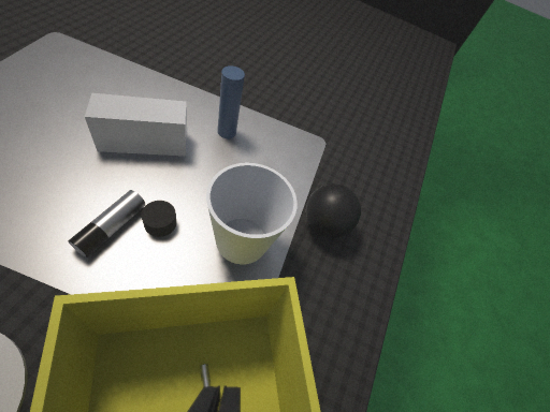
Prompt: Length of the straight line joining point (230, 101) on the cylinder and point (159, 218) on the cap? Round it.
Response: 15 cm.

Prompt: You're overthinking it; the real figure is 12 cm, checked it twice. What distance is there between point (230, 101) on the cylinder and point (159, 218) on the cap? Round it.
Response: 12 cm.

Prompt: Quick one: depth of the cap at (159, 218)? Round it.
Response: 24 cm.

